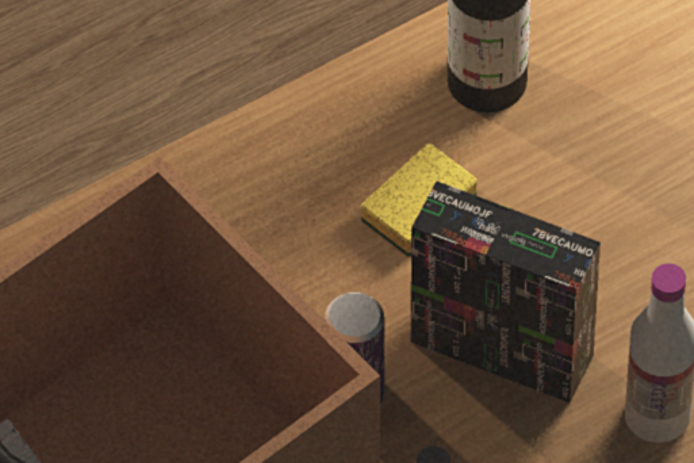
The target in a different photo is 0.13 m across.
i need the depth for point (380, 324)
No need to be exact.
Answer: 4.6 m
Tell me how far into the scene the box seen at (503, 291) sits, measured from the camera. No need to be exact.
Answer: 4.6 m
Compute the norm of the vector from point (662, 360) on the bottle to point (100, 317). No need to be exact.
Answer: 0.5 m
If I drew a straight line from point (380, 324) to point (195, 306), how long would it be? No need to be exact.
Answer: 0.2 m
